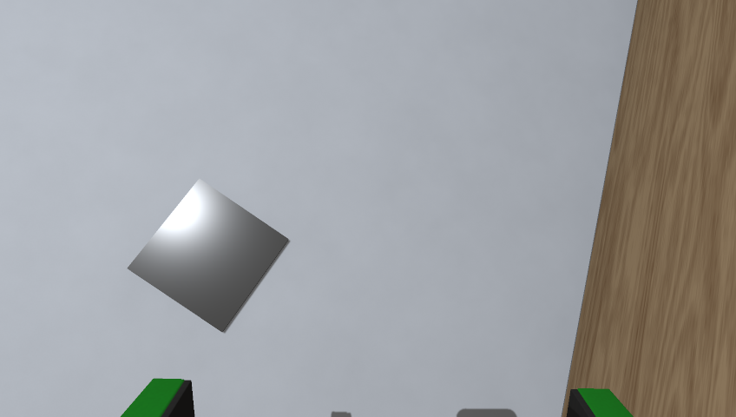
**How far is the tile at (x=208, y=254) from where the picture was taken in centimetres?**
33.2

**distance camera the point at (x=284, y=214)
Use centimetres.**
35

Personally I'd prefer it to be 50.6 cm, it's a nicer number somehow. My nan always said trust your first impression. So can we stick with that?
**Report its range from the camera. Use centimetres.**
35

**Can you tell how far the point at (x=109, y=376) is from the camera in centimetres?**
31.1

